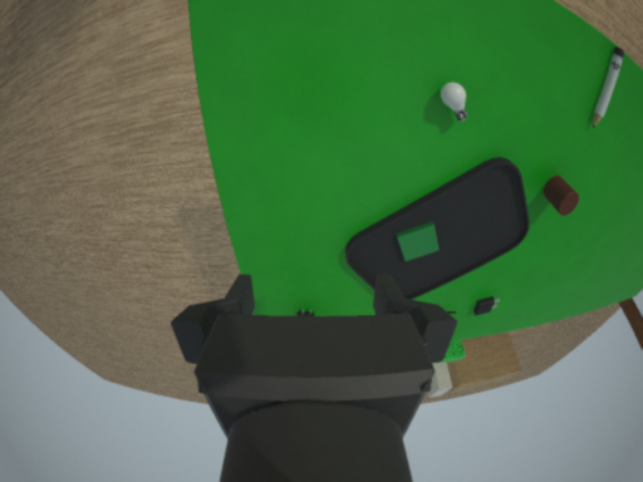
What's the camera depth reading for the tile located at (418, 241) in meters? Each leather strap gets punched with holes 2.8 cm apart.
0.339 metres
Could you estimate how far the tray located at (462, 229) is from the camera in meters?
0.334 metres
